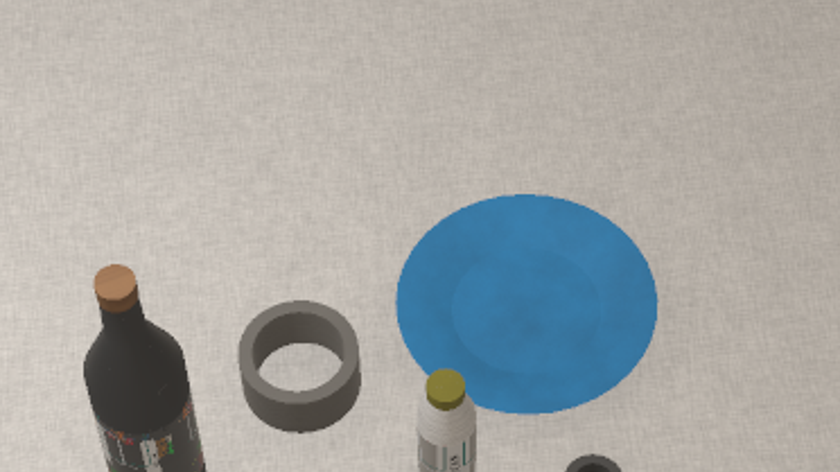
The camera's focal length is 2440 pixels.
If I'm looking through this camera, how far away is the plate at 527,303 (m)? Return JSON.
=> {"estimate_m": 2.1}
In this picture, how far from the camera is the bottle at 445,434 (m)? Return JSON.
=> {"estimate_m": 1.9}
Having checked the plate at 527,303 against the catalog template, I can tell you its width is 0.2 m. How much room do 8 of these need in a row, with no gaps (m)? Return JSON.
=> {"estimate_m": 1.6}
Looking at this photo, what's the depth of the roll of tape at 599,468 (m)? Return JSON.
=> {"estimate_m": 1.8}
